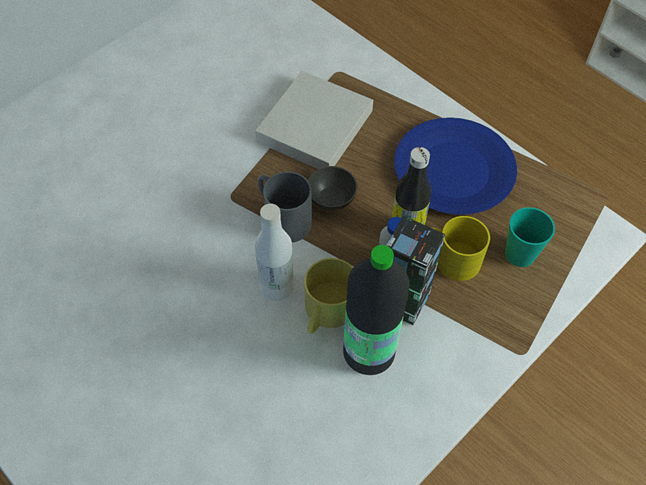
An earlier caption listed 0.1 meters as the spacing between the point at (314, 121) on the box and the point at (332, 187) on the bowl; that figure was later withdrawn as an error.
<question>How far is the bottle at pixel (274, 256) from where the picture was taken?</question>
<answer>About 1.21 meters.</answer>
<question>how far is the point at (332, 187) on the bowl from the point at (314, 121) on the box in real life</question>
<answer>About 0.15 meters.</answer>
